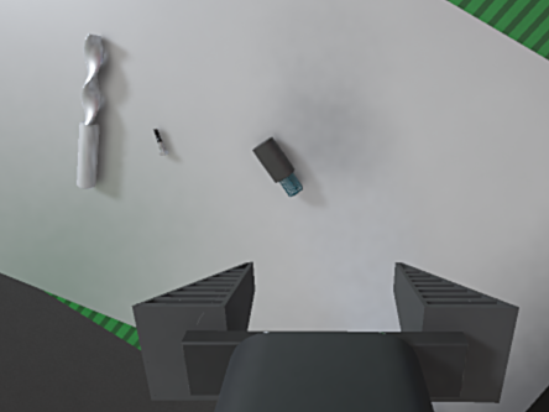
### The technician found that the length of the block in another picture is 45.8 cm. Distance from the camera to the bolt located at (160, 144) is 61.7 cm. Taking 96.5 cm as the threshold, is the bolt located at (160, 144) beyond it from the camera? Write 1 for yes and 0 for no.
0

